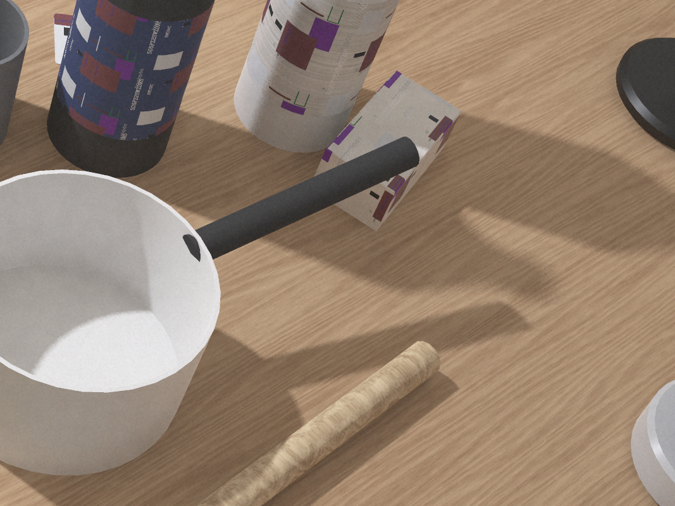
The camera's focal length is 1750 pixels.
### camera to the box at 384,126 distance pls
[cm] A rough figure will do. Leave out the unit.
129

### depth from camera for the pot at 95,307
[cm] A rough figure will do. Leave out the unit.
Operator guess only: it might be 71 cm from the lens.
116

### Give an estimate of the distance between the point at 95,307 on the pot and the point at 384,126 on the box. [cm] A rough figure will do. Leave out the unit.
27

